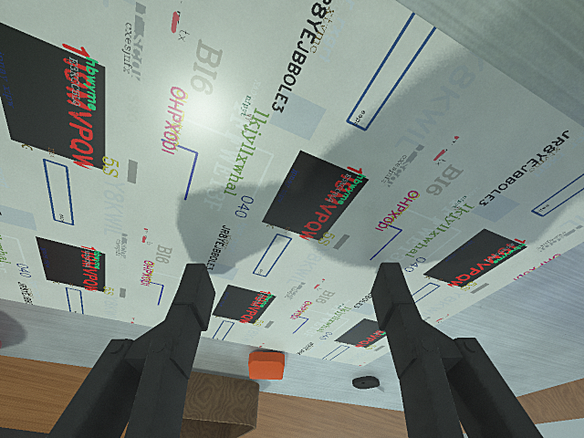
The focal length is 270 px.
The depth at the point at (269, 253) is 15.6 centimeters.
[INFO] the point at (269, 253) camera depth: 15.6 centimeters.
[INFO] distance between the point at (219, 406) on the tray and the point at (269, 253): 21.8 centimeters.
